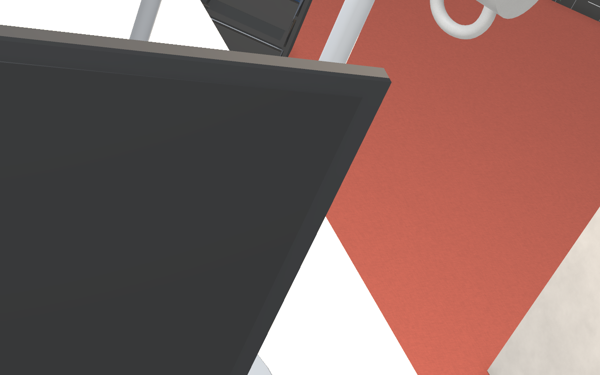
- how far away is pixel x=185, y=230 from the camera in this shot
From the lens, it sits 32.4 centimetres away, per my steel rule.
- 32.4 centimetres
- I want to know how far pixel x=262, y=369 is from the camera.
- 65.9 centimetres
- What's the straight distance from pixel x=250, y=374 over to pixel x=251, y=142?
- 36.5 centimetres
